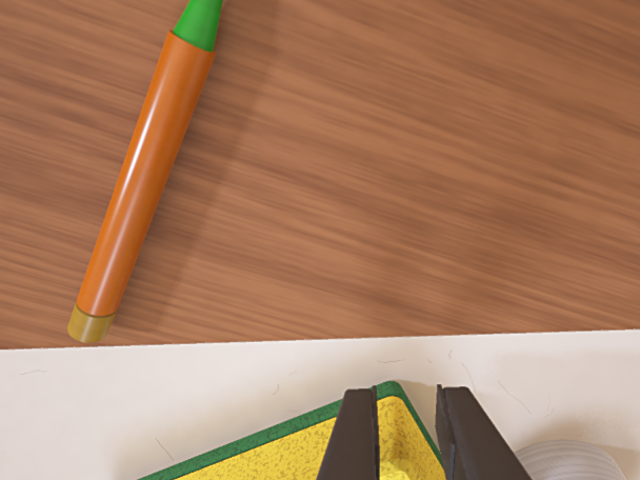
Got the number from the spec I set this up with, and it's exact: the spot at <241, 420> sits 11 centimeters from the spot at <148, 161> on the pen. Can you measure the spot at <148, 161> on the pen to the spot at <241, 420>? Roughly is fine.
No need to estimate: it's 11 centimeters.
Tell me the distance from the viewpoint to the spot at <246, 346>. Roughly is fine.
The depth is 17 centimeters.
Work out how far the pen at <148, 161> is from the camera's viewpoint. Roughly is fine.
13 centimeters from the camera.
